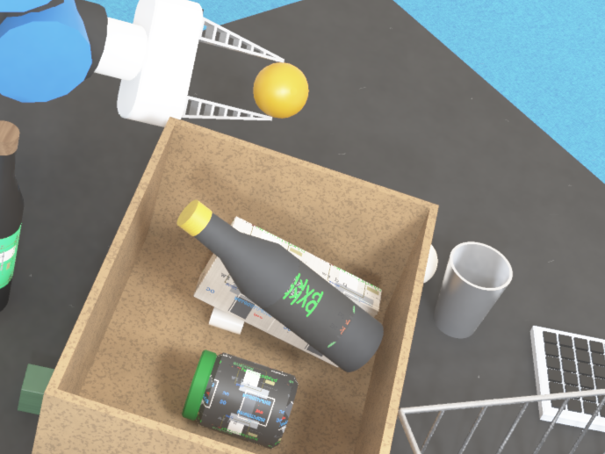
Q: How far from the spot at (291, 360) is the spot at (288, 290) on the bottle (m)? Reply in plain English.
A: Taking depth into account, the spot at (288, 290) on the bottle and the spot at (291, 360) are 0.2 m apart.
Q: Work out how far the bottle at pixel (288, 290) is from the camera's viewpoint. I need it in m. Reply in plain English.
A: The camera sees the bottle at pixel (288, 290) at a depth of 1.36 m.
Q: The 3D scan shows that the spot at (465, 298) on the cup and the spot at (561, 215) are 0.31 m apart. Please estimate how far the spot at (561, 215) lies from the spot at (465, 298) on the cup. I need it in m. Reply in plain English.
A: Going straight from the spot at (465, 298) on the cup to the spot at (561, 215) covers 0.31 m.
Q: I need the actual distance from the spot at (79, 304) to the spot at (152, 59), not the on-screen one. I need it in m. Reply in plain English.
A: The Euclidean distance from the spot at (79, 304) to the spot at (152, 59) measures 0.27 m.
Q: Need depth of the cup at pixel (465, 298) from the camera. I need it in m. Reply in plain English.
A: The range from the camera to the cup at pixel (465, 298) is 1.57 m.
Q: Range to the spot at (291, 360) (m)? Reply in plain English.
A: The z-distance from the camera to the spot at (291, 360) is 1.53 m.
